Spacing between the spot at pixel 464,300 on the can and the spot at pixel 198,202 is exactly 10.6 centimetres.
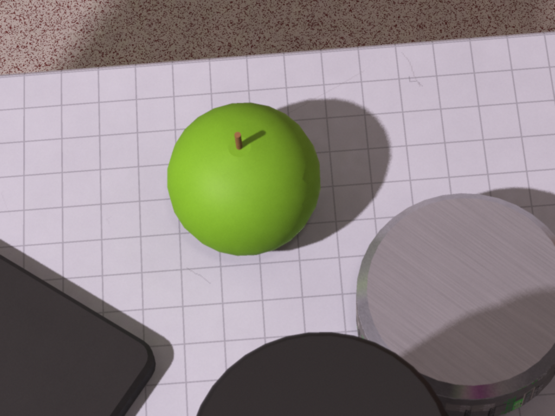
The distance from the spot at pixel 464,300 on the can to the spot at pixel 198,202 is 10.6 centimetres.
